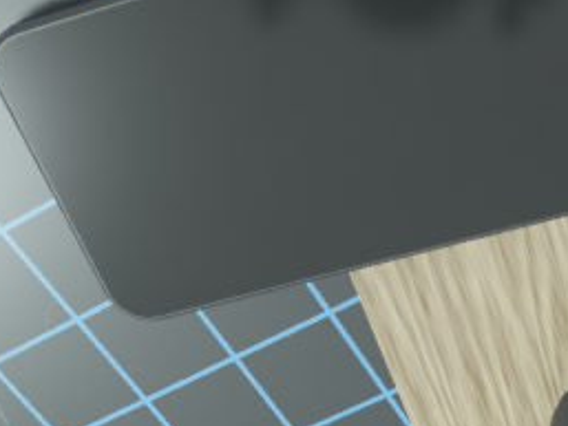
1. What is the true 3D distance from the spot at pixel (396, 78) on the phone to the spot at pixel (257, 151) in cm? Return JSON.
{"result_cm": 3.5}
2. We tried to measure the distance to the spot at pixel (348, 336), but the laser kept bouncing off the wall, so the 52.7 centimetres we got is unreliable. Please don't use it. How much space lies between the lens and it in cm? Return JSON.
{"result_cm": 25.8}
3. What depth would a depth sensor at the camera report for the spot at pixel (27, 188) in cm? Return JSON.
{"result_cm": 25.2}
